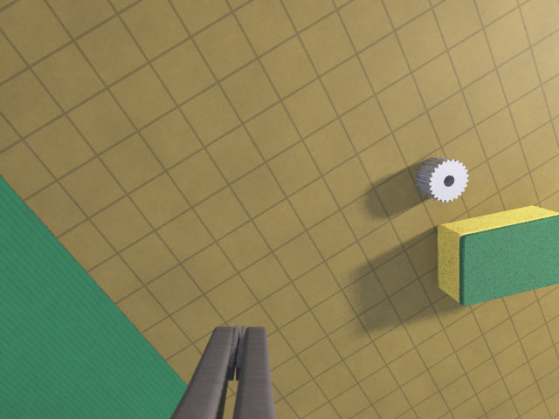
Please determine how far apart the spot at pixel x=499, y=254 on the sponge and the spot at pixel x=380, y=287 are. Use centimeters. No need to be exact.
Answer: About 11 centimeters.
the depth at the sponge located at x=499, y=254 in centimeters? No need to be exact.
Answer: About 30 centimeters.
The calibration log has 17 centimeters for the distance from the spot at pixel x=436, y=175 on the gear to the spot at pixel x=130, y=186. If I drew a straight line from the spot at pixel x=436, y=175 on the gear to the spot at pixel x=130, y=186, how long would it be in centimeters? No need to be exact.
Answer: 17 centimeters.
